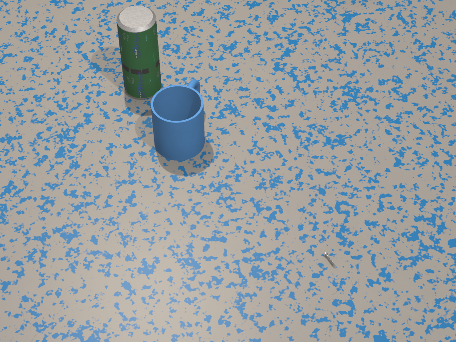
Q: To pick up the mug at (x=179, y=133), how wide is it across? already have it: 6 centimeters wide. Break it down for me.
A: True span = 6.0 cm, as given
There's nothing to calculate: the width is 6.0 cm.
